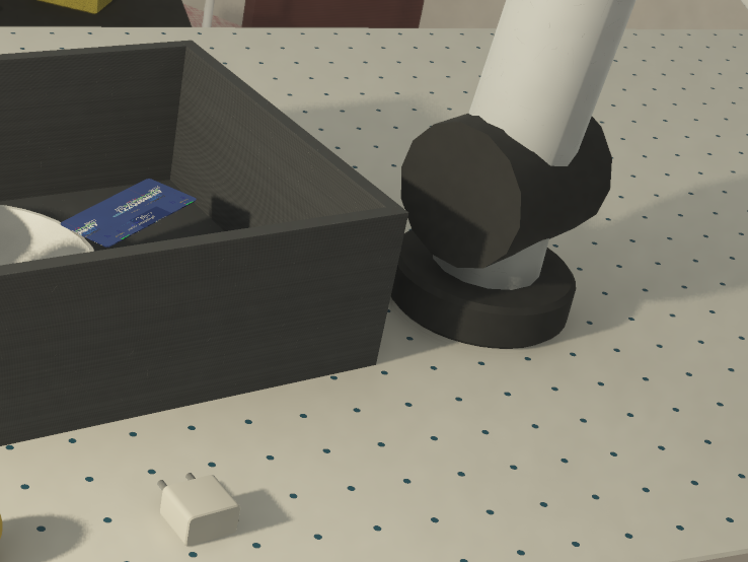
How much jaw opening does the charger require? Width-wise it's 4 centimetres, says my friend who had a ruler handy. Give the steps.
True size ≈ 4.0 cm (as stated)
So the width is 4.0 cm.
